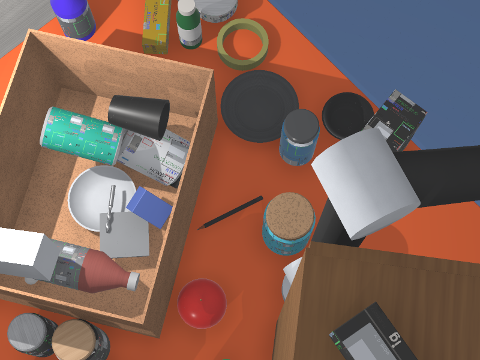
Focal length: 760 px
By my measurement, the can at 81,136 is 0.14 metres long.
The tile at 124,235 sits 1.493 metres from the camera.
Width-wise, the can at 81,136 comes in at 0.075 metres.
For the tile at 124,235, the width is 0.095 metres.
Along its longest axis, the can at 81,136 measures 0.14 metres.
